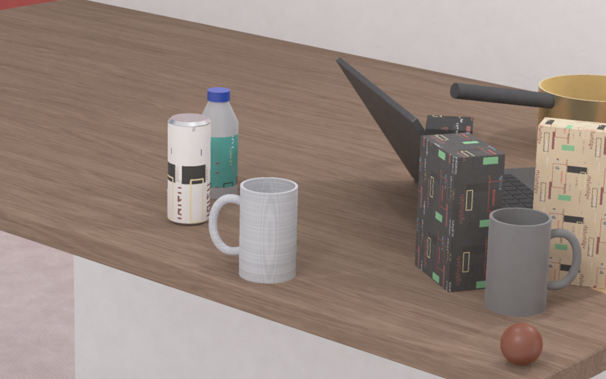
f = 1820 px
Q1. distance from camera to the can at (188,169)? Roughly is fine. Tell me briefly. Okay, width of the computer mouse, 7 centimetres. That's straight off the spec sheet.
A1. 225 centimetres from the camera.

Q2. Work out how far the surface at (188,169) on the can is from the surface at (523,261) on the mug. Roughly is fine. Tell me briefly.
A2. It comes to 48 centimetres.

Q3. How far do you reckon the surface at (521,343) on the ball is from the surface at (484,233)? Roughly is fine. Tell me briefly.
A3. roughly 25 centimetres

